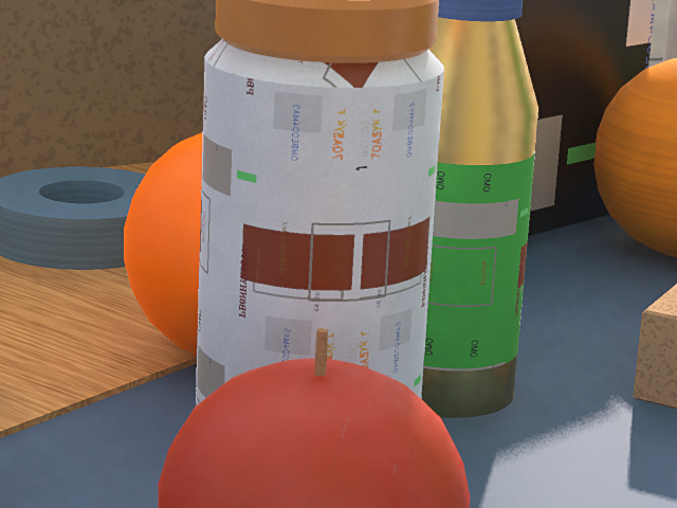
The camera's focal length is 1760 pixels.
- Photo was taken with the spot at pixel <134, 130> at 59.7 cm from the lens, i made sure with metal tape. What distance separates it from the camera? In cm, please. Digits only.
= 59.7
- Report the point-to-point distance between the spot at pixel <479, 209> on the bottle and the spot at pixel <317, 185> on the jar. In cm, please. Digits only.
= 7.4
